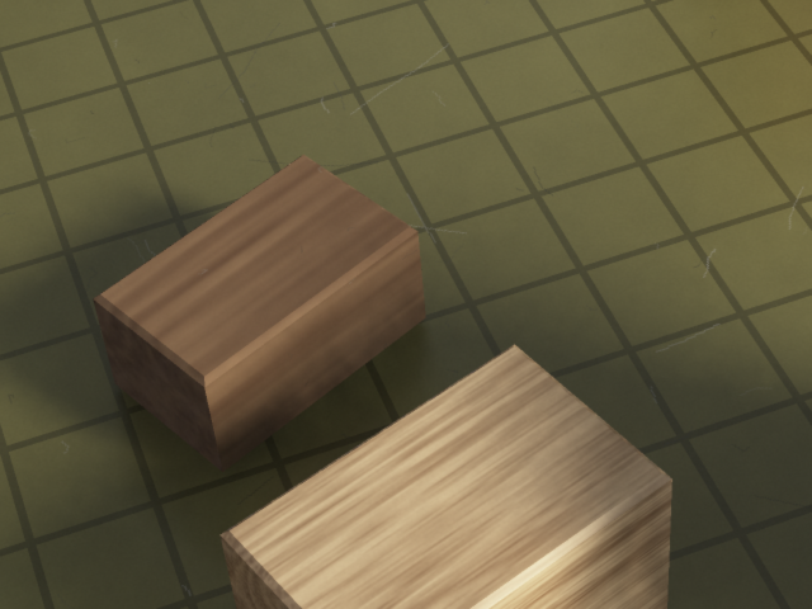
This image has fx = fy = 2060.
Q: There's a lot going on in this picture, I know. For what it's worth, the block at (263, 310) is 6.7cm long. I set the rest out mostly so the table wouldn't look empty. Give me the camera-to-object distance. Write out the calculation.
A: True size = 6.7 cm (given)
Endpoints: (137, 401), (387, 211)
Size in pixels = √((387 - 137)² + (401 - 211)²) = 314 px
Depth = focal length · true size / size in pixels = 2060 · 6.7 / 314 = 44.0 cm
